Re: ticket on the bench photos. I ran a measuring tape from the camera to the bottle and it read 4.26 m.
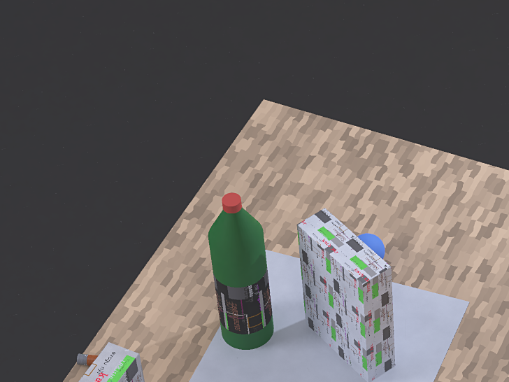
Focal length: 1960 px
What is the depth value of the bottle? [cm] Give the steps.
Depth = 426.0 cm (as stated)
No estimate is needed, so the answer is 426.0 cm.
